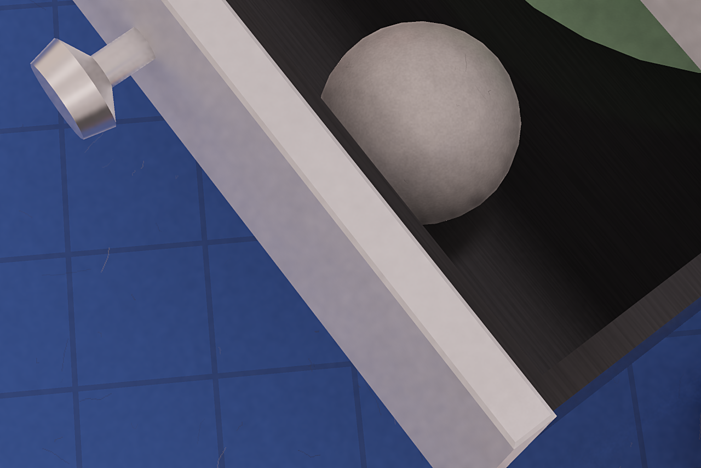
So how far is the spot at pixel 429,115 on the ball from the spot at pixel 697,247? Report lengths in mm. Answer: Approximately 103 millimetres
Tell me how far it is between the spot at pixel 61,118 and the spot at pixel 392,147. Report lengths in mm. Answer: Approximately 230 millimetres
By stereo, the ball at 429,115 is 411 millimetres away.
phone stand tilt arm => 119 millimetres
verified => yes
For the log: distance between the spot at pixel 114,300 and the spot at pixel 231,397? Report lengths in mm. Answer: Approximately 57 millimetres
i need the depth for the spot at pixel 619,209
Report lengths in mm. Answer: Approximately 465 millimetres
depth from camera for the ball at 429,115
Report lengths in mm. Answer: 411 millimetres
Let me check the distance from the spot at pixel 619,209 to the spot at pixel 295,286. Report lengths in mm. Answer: Approximately 99 millimetres
